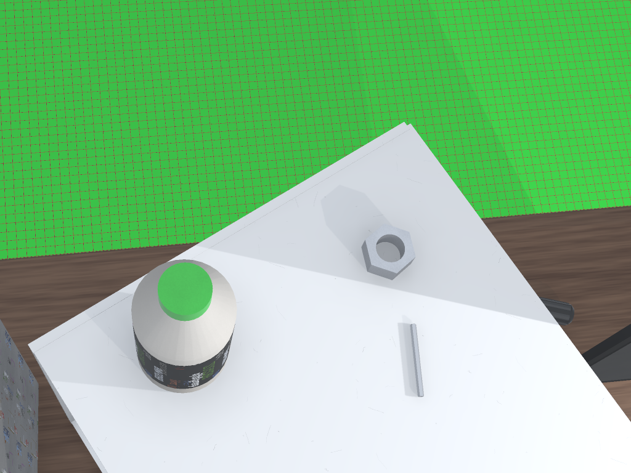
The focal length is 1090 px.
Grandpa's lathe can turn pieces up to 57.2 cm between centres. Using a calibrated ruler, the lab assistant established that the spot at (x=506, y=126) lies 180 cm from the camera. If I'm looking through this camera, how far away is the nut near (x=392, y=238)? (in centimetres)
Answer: 65.6 cm
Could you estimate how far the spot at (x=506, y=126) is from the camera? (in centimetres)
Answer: 180 cm
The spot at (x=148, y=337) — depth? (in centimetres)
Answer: 53.6 cm
